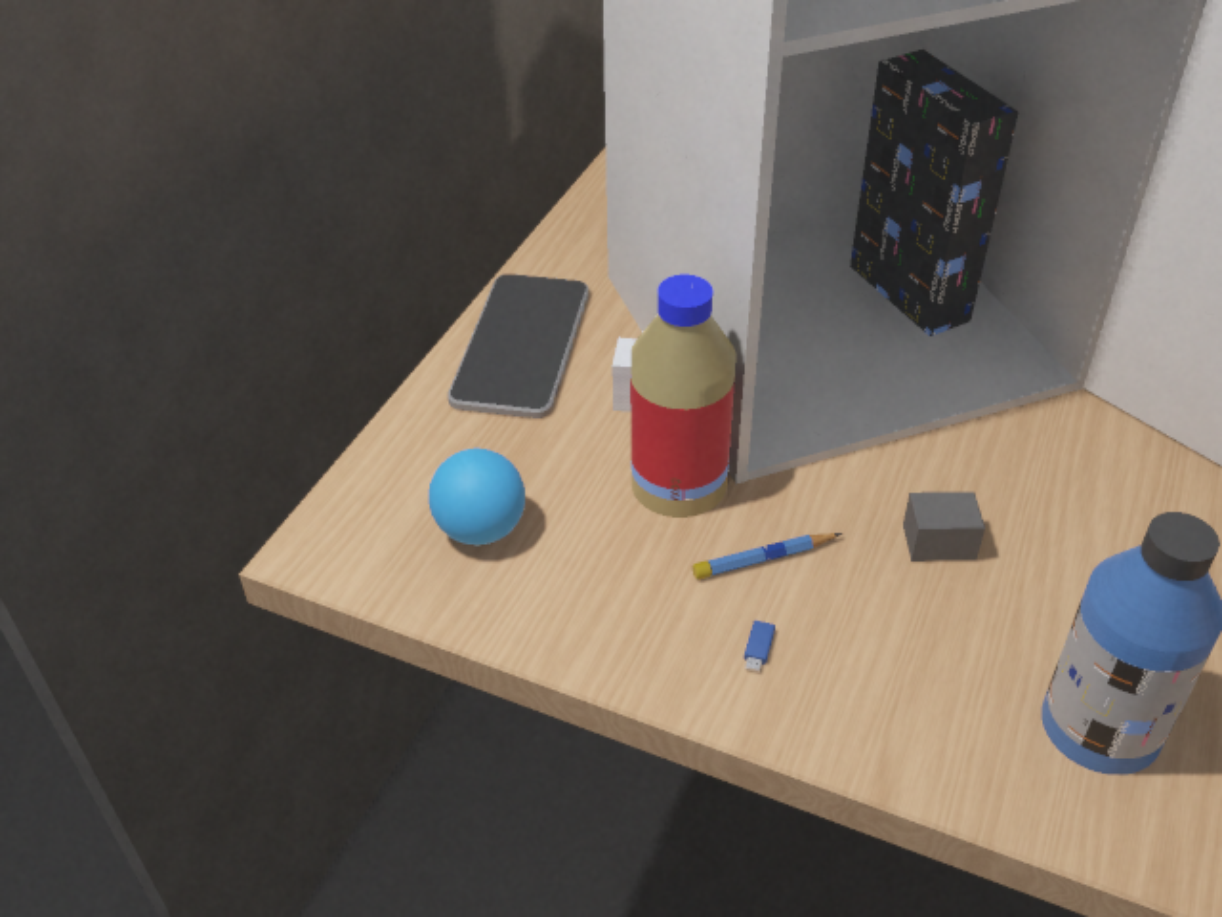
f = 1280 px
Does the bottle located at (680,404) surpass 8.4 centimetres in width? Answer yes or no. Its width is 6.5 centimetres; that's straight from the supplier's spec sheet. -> no
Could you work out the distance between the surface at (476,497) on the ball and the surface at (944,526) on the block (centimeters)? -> 30.2 centimetres
